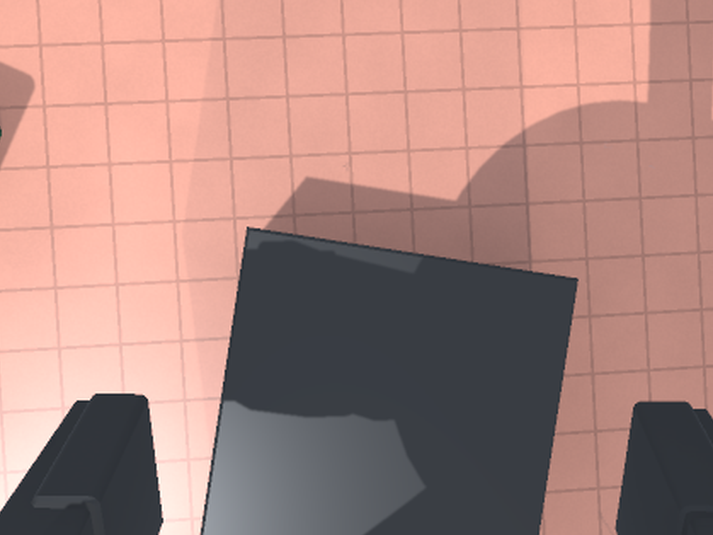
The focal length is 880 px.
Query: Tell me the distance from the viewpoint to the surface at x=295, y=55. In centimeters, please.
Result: About 24.1 centimeters from the camera.
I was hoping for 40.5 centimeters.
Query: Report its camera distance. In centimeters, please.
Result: About 24.1 centimeters from the camera.
